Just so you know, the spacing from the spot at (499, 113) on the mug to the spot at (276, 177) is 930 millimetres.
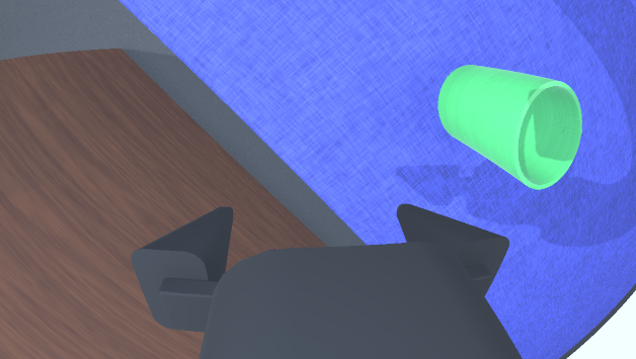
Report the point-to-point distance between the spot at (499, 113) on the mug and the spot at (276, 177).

930 millimetres.

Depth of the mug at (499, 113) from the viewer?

139 millimetres.

